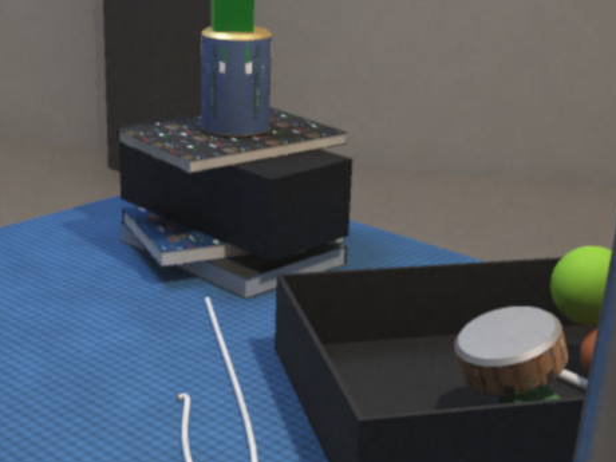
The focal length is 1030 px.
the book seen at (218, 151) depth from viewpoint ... 1051 millimeters
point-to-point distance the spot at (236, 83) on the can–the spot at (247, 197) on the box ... 123 millimeters
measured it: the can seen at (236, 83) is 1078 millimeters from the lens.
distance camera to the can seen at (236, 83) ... 1078 millimeters
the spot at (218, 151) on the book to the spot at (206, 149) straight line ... 16 millimeters
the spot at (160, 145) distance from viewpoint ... 1067 millimeters
